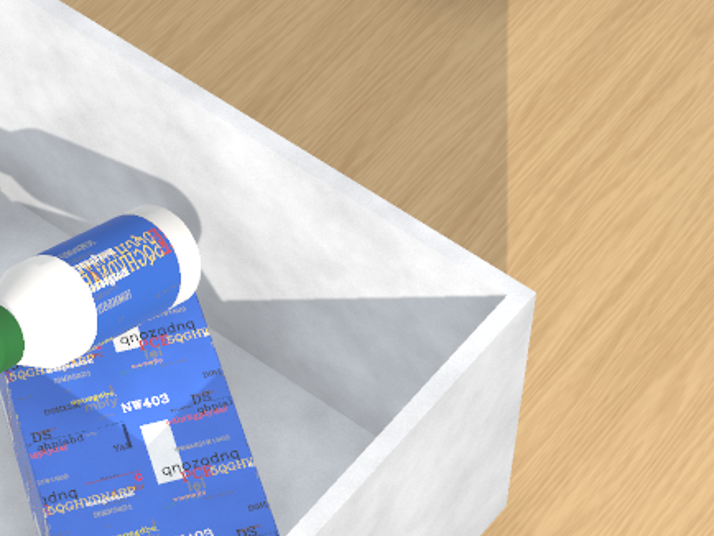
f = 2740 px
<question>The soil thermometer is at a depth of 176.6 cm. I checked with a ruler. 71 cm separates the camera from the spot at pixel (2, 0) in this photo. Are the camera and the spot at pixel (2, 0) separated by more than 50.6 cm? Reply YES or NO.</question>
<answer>YES</answer>
